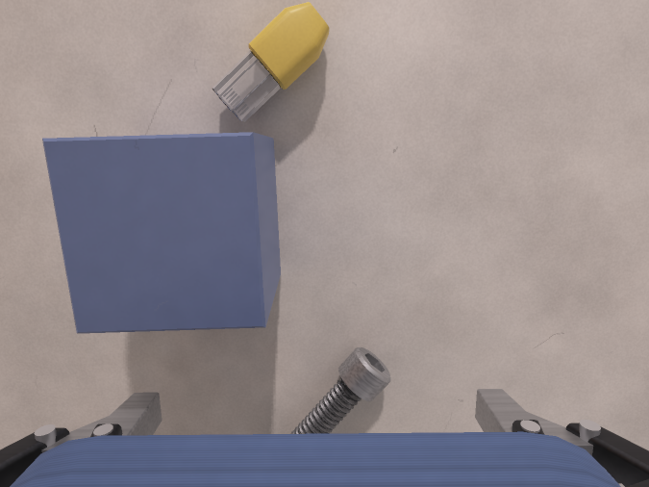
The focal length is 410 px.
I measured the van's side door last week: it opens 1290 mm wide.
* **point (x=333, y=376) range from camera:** 146 mm
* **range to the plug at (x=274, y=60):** 109 mm
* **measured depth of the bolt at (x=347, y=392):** 135 mm
